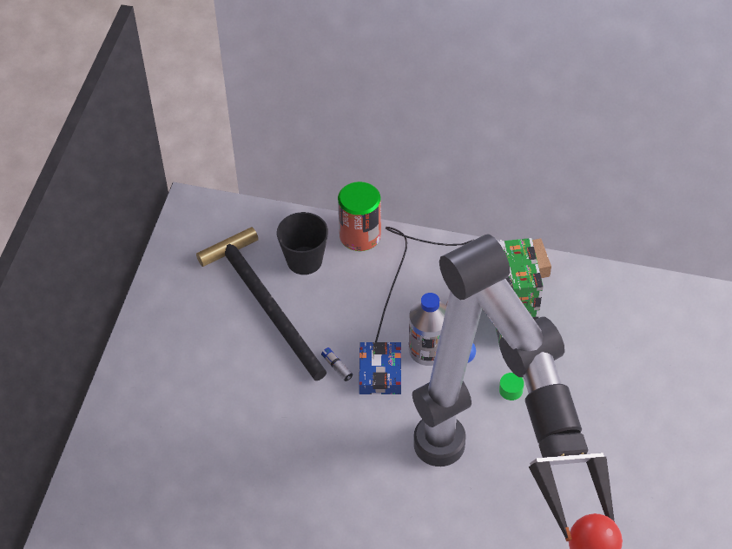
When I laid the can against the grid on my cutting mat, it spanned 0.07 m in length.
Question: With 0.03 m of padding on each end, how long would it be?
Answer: 0.13 m

